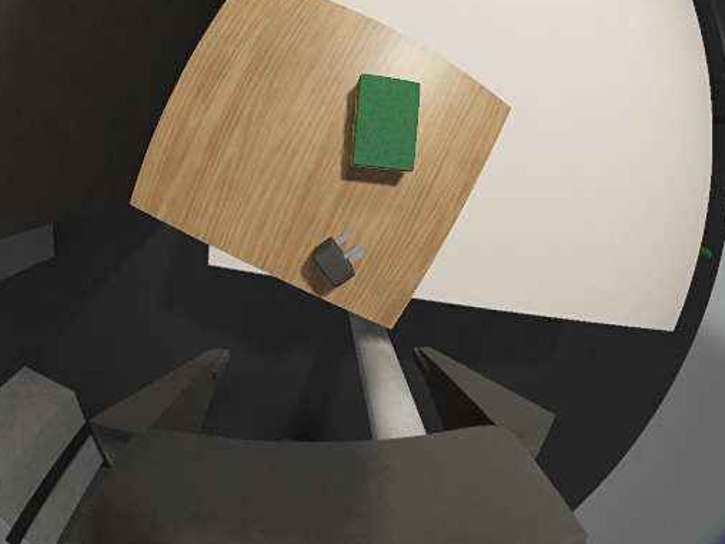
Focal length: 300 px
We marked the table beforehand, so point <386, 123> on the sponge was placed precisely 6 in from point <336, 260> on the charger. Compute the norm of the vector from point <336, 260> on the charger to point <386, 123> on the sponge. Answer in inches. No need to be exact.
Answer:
You said it's 6 in.
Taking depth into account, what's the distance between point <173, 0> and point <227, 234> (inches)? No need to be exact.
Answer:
33 in
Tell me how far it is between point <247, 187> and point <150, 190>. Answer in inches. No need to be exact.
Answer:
5 in
